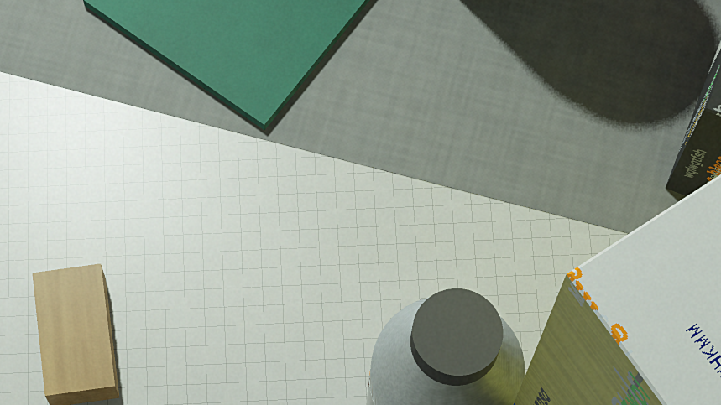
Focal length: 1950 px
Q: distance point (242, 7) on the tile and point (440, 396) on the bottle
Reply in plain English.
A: A straight line from point (242, 7) on the tile to point (440, 396) on the bottle would be 25 cm long.
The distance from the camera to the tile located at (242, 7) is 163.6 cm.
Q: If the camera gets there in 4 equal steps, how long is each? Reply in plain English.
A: It works out to 40.9 cm.
